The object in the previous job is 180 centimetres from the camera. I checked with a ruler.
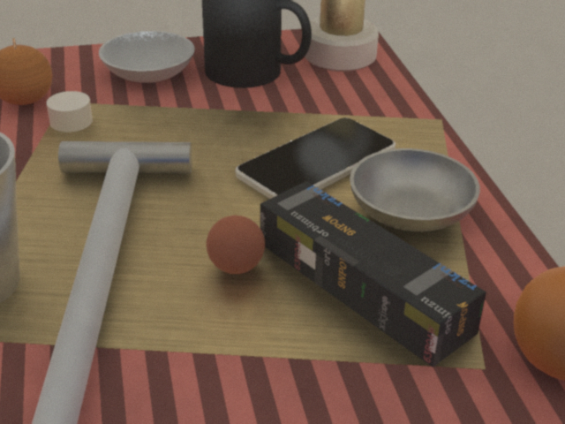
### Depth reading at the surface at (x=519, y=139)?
The distance from the camera to the surface at (x=519, y=139) is 251.1 centimetres.

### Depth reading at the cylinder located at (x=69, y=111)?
The cylinder located at (x=69, y=111) has a depth from the camera of 77.6 centimetres.

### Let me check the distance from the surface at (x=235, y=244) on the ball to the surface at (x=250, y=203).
Measured point to point, the surface at (x=235, y=244) on the ball and the surface at (x=250, y=203) are 10.6 centimetres apart.

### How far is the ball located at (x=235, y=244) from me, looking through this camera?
The depth of the ball located at (x=235, y=244) is 59.6 centimetres.

